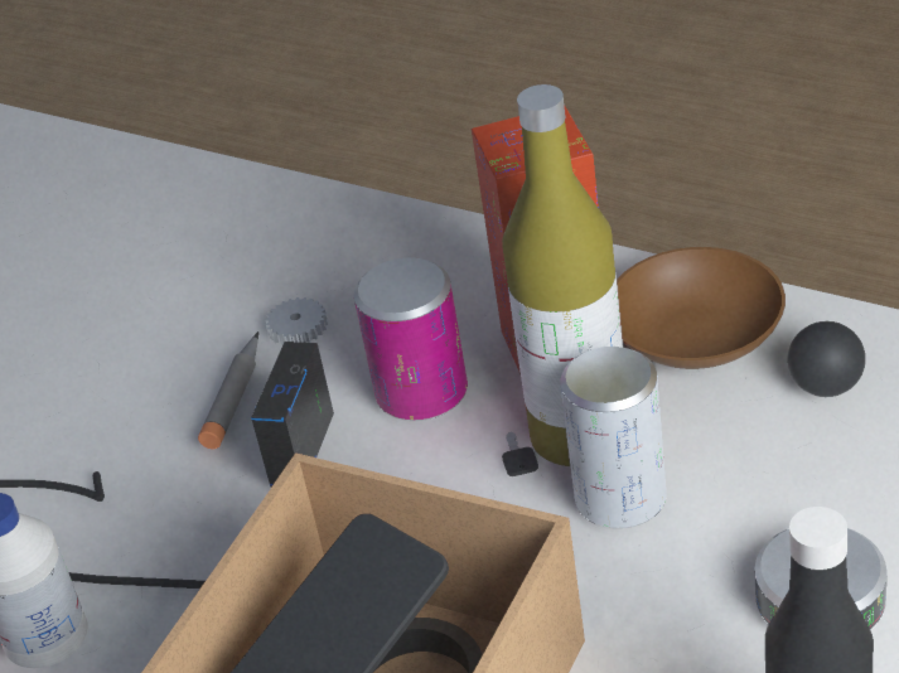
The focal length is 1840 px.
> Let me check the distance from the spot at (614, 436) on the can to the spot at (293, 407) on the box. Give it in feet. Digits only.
0.8
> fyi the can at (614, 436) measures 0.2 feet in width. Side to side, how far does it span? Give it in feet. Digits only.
0.2
